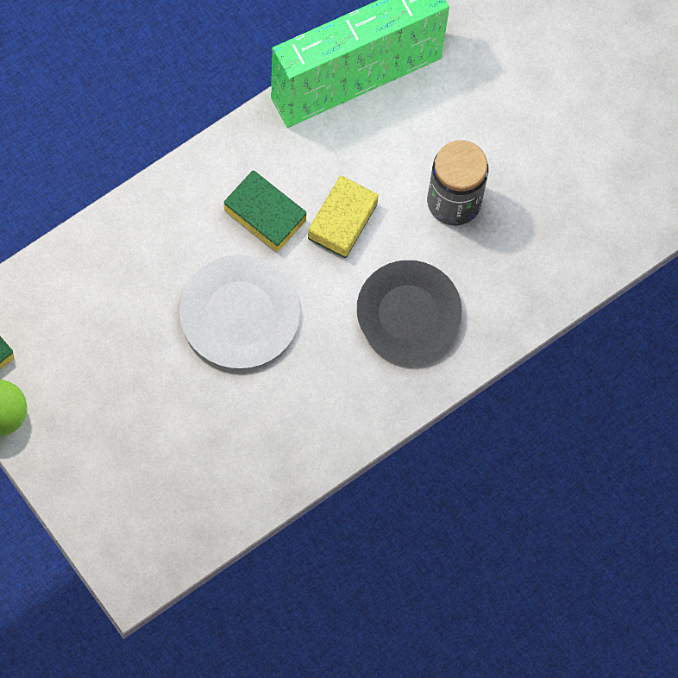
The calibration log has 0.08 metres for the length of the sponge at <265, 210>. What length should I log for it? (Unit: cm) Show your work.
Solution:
Physical size = 8.0 cm (from the question)
So the length is 8.0 cm.
